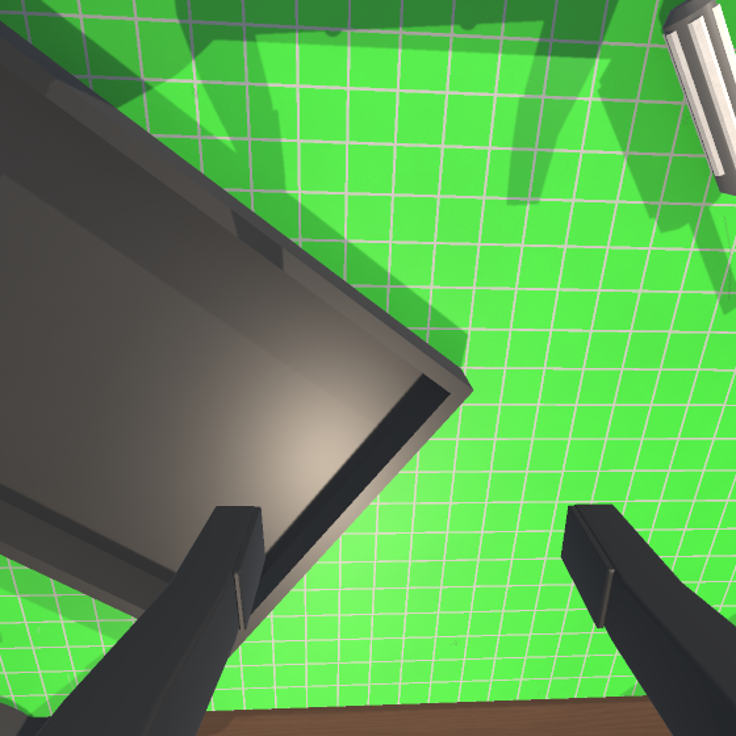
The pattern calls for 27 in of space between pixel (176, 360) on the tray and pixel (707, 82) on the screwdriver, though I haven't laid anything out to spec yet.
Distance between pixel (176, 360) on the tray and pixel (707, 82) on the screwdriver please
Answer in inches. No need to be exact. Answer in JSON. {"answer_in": 8}
